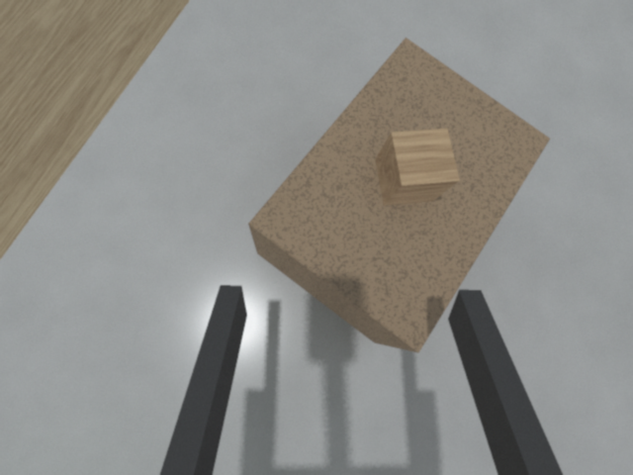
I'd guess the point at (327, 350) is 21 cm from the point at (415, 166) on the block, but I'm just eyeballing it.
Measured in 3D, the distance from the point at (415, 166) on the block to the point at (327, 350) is 15 cm.
